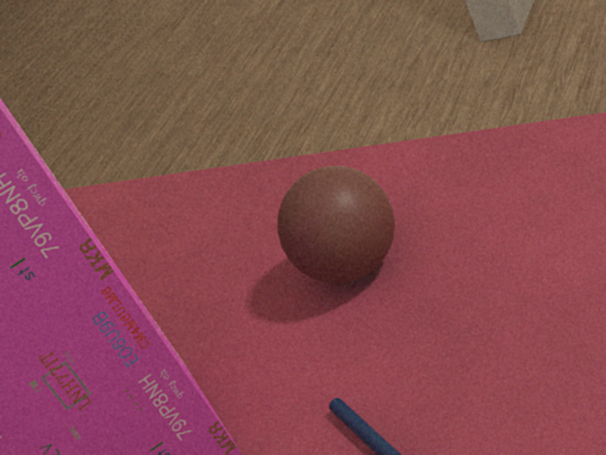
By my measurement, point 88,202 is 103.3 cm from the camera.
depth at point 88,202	103.3 cm
